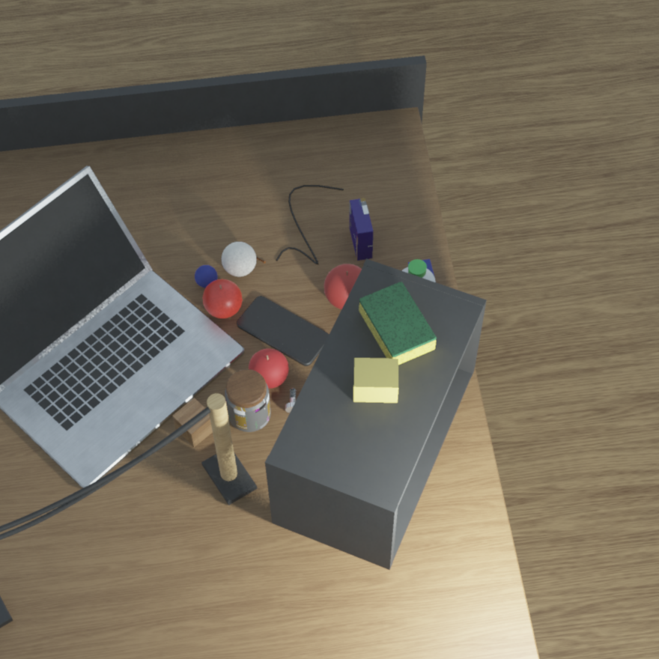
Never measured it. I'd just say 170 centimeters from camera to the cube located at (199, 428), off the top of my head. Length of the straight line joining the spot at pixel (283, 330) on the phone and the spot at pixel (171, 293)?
The spot at pixel (283, 330) on the phone and the spot at pixel (171, 293) are 21 centimeters apart.
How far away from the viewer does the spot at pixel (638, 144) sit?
Seen from the camera, the spot at pixel (638, 144) lies at a depth of 324 centimeters.
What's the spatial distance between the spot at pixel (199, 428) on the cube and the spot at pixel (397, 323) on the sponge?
From the spot at pixel (199, 428) on the cube to the spot at pixel (397, 323) on the sponge it is 38 centimeters.
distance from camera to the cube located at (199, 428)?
The cube located at (199, 428) has a depth from the camera of 205 centimeters.
